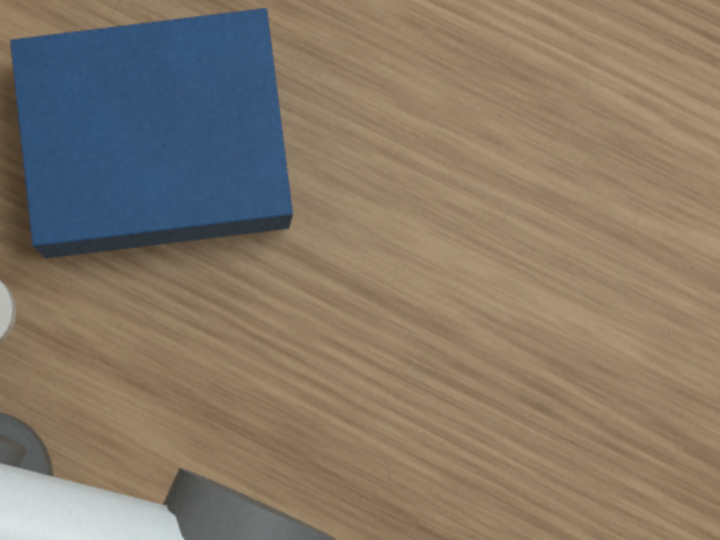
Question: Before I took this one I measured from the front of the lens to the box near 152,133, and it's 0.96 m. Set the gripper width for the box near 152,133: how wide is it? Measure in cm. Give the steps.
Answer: Depth ≈ 96.0 cm (from the question)
Edge pixels: (22, 149), (281, 117)
Size in pixels = sqrt((281 - 22)^2 + (149 - 117)^2) = 261 px
Focal length ≈ 1330 px
Real size = depth * size in pixels / focal length = 96.0 * 261 / 1330 = 18.8 cm
